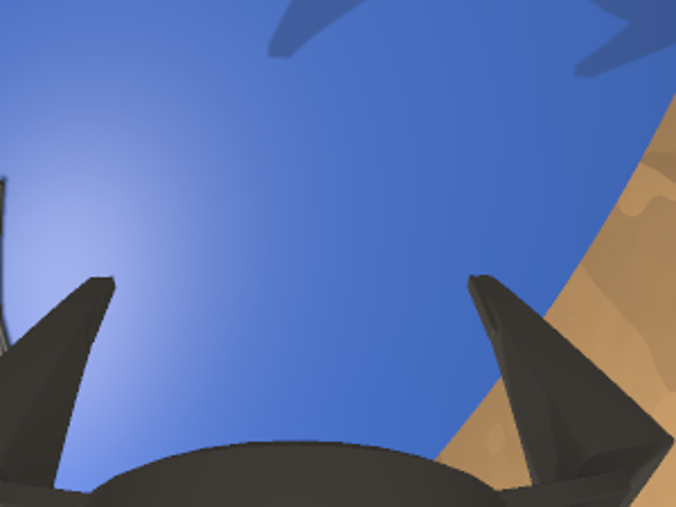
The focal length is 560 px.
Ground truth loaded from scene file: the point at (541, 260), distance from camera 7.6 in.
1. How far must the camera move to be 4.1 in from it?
3.5 in
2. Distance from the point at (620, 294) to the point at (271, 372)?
13.3 in
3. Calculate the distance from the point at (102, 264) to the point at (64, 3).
3.6 in
